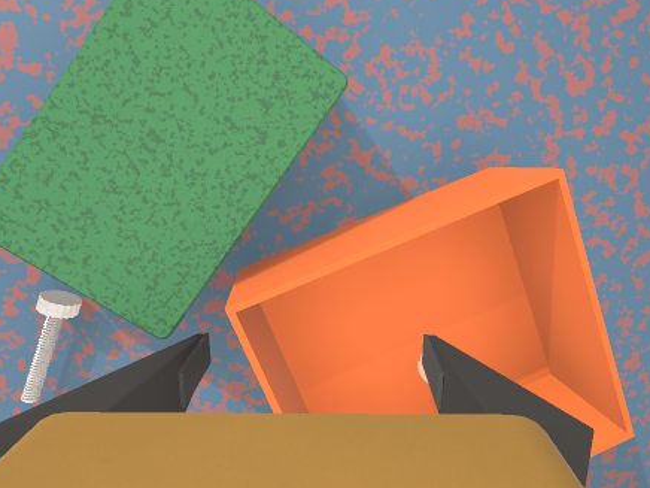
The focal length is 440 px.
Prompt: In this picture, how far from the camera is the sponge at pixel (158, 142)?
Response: around 147 mm

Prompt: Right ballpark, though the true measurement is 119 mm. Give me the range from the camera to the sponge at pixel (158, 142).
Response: 119 mm

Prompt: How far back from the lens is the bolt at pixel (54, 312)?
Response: around 137 mm

